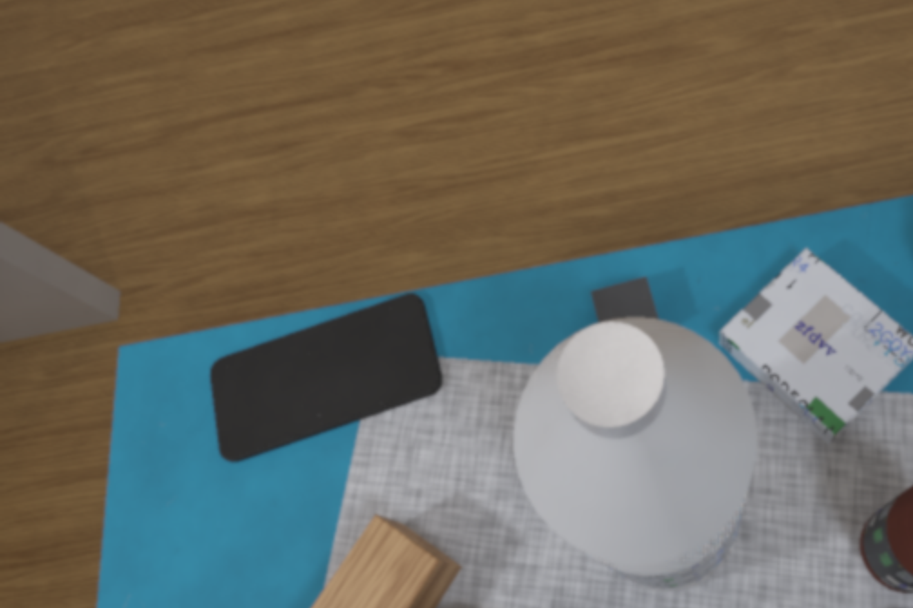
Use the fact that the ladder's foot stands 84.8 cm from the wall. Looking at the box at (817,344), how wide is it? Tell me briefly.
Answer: Looks like 9 cm.
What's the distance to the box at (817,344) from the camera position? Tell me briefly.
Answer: About 52.4 cm.
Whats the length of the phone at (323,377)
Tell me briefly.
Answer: My estimate is 15.4 cm.
